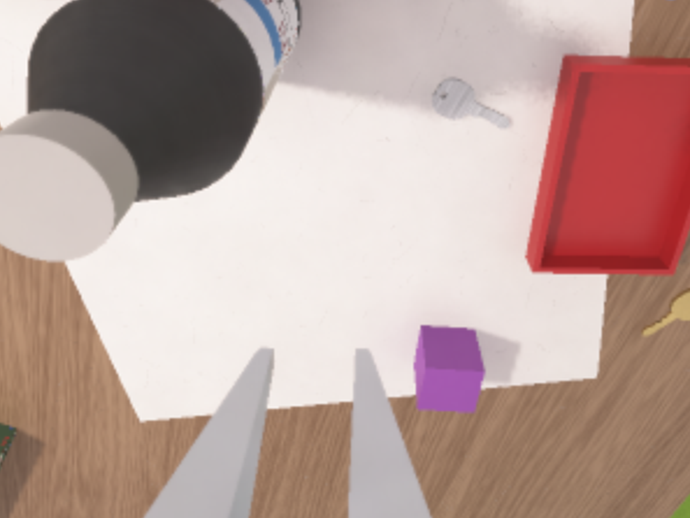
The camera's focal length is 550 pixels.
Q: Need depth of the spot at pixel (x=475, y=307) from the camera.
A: Approx. 376 mm.
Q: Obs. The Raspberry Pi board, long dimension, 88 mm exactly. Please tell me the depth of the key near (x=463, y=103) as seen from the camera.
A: Approx. 285 mm.
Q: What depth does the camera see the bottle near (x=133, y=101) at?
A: Approx. 129 mm.
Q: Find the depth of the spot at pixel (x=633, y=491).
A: Approx. 494 mm.
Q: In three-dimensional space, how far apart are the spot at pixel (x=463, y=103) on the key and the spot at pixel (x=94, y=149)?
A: Approx. 217 mm.
